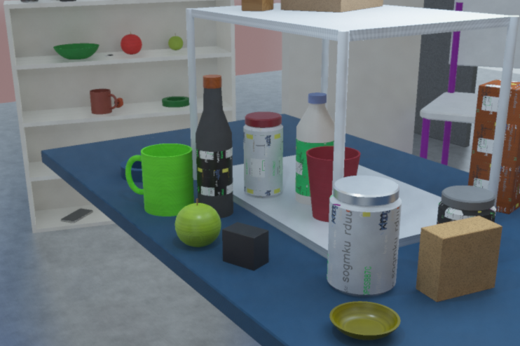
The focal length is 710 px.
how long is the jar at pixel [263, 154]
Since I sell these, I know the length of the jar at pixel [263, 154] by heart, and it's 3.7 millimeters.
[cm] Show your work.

3.7 millimeters can't be right, so I'll go by the picture.
Depth ≈ 120.7 cm
Endpoints: (263, 111), (263, 197)
Size in the image = 197 - 111 = 86 px
Real size = depth × size in the image / focal length = 120.7 × 86 / 710 = 14.6 cm
